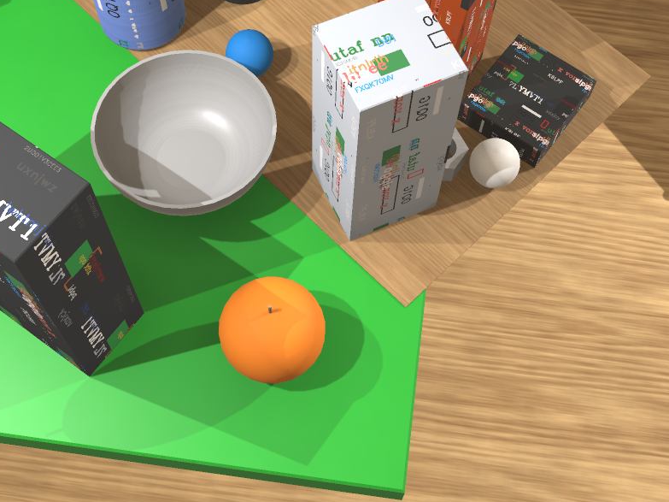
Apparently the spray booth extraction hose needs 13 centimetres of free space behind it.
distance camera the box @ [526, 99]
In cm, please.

81.1 centimetres.

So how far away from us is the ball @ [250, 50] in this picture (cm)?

81.1 centimetres.

